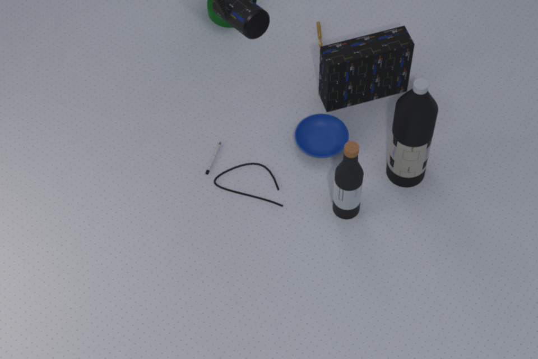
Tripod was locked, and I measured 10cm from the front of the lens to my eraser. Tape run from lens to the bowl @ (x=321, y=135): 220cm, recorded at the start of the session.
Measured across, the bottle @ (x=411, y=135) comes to 9cm.
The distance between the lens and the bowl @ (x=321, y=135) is 220cm.
